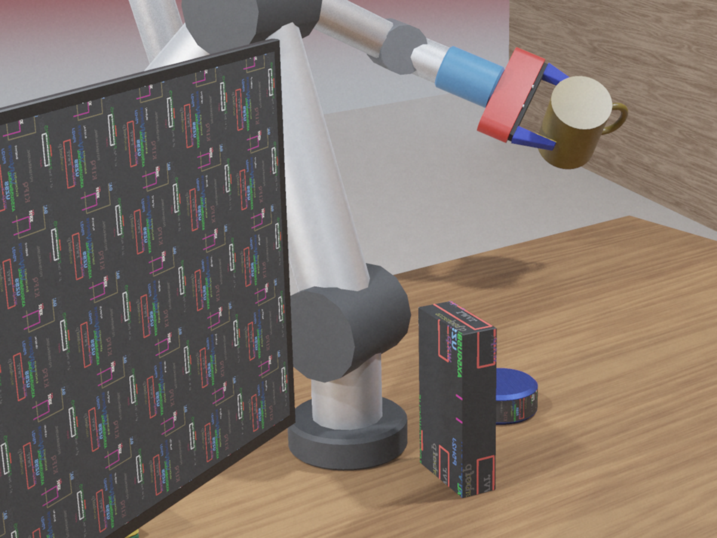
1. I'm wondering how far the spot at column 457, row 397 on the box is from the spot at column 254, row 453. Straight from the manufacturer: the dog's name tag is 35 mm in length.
~251 mm
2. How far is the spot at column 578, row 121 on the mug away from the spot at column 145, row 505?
~938 mm
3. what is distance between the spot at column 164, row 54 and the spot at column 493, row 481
~536 mm
